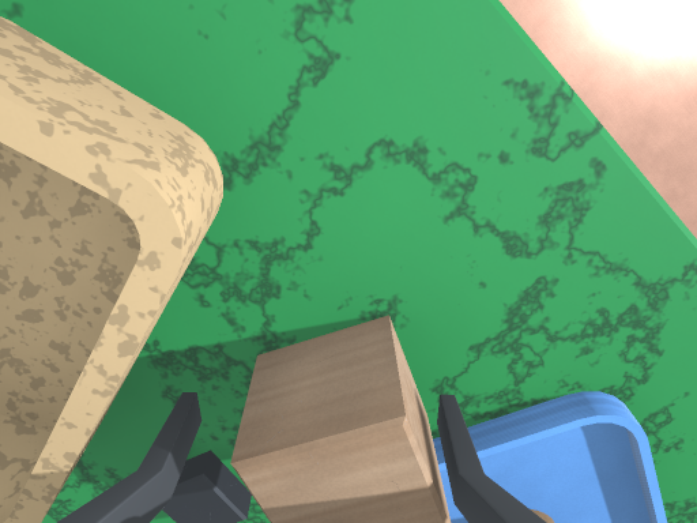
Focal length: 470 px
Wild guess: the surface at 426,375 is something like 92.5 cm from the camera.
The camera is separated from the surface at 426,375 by 15.1 cm.
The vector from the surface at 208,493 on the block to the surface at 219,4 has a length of 14.5 cm.
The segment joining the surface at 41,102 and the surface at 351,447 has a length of 9.1 cm.
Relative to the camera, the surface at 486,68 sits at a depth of 11 cm.
